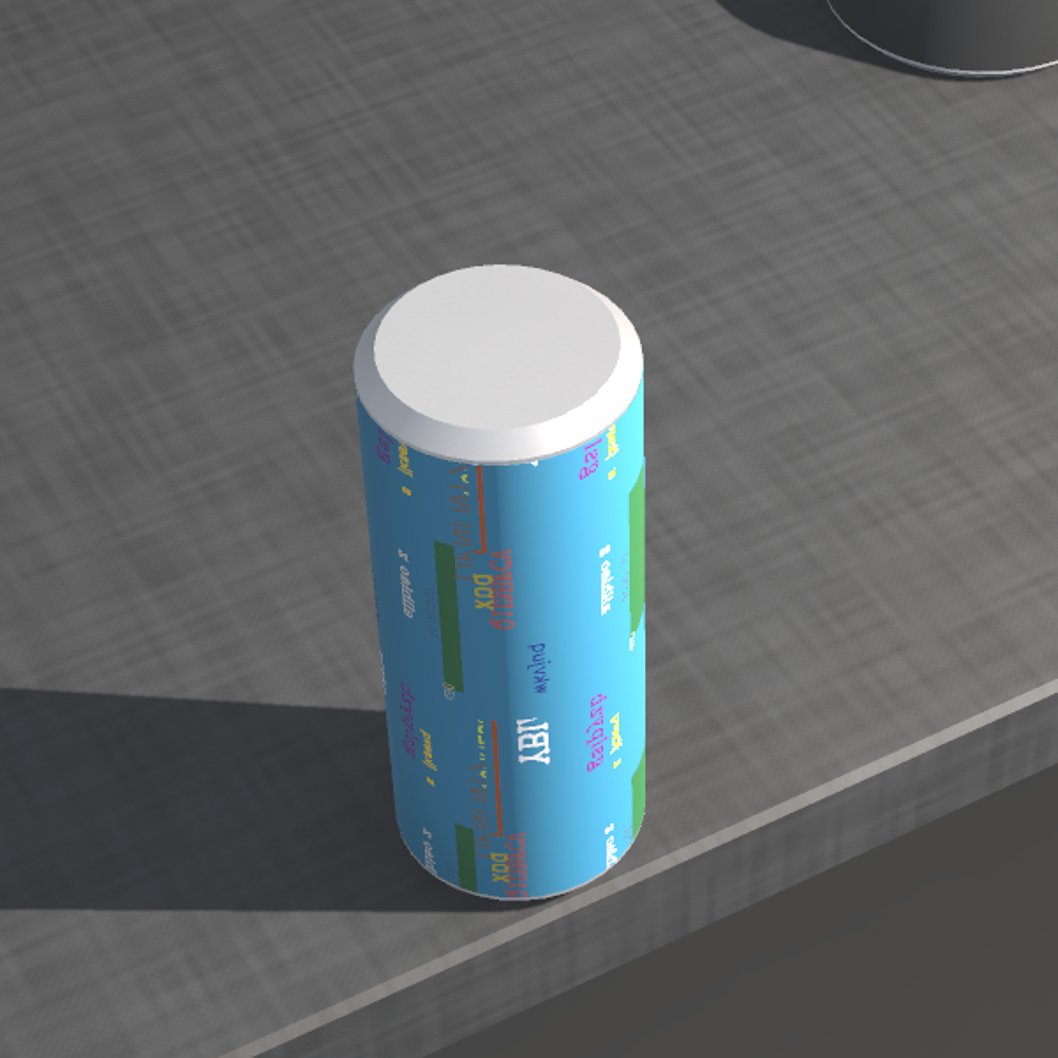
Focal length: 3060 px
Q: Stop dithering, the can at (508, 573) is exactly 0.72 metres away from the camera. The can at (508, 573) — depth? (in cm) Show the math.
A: Depth ≈ 72.0 cm (from the question)
There's nothing to calculate: the depth is 72.0 cm.
